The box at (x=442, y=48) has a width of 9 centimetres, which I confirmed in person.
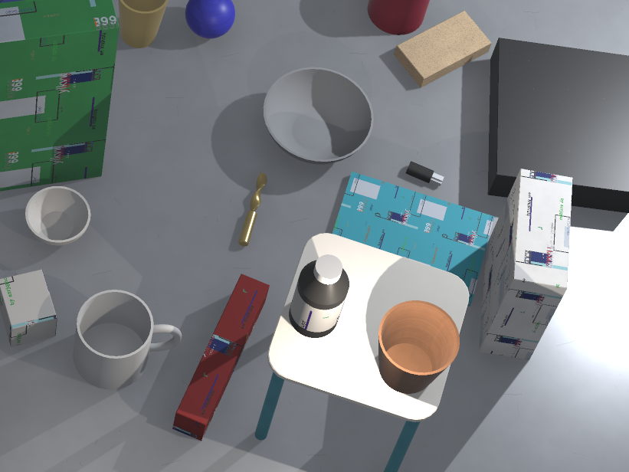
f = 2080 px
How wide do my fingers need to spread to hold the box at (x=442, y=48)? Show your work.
True size: about 9.0 cm, as given
No estimate is needed, so the answer is 9.0 cm.
